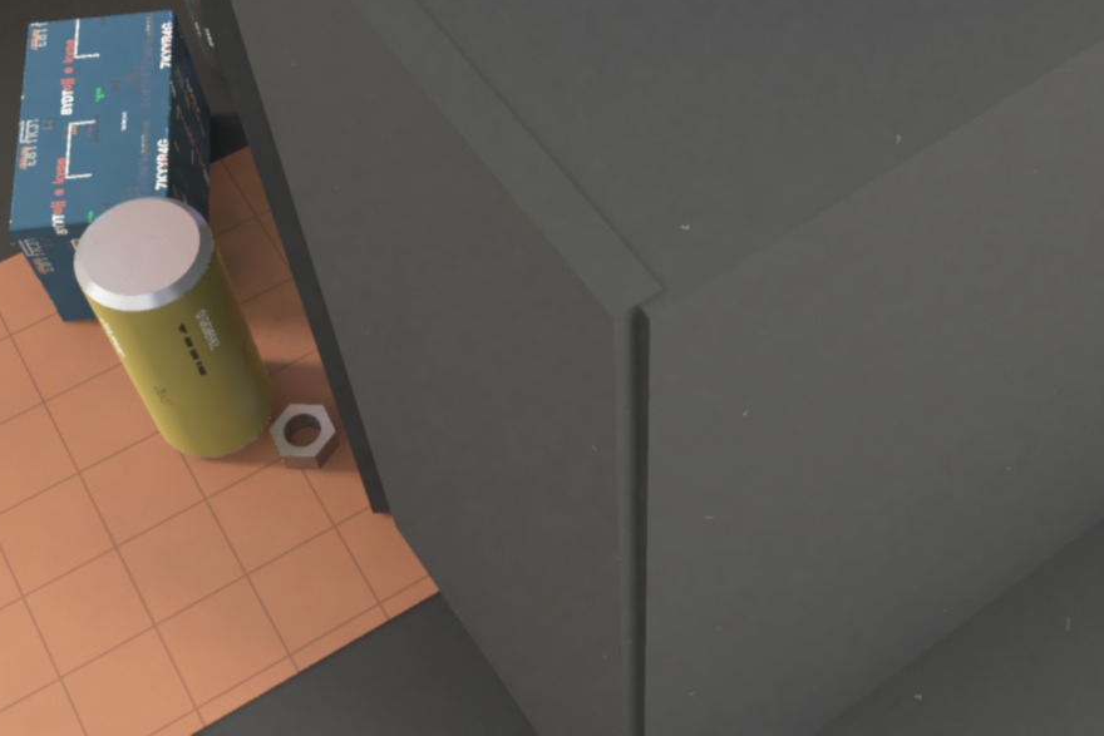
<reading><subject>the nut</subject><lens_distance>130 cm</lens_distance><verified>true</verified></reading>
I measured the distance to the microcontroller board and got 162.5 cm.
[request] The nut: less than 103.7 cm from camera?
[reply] No
